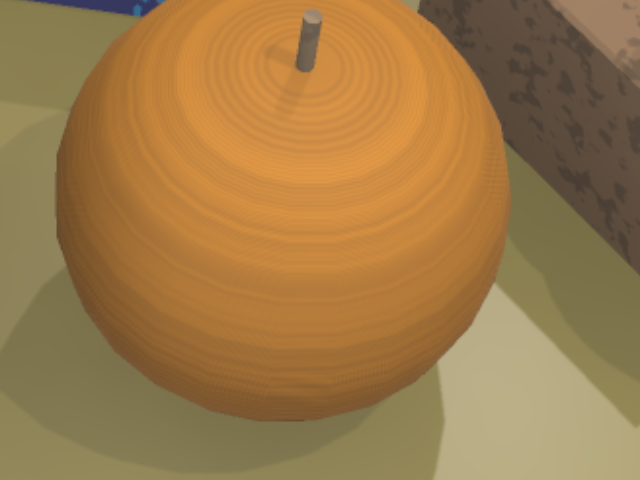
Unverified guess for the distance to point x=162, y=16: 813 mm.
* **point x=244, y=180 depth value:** 317 mm
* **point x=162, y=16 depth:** 336 mm
